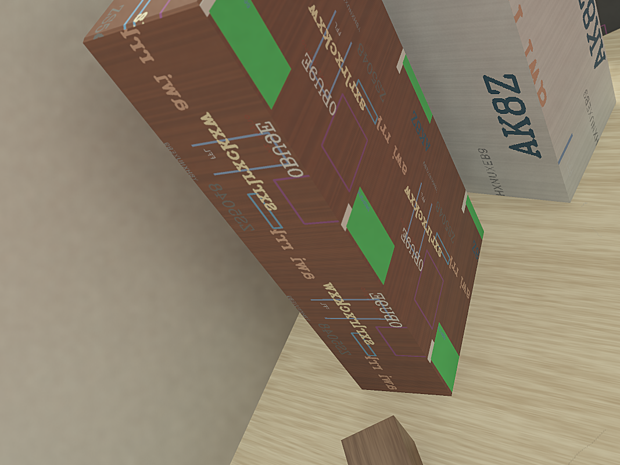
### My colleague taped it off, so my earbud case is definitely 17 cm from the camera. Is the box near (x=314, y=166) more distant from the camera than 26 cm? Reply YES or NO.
NO

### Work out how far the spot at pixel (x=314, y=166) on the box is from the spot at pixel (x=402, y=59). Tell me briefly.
Just about 8 cm.

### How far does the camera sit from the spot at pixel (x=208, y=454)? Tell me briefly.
28 cm, roughly.

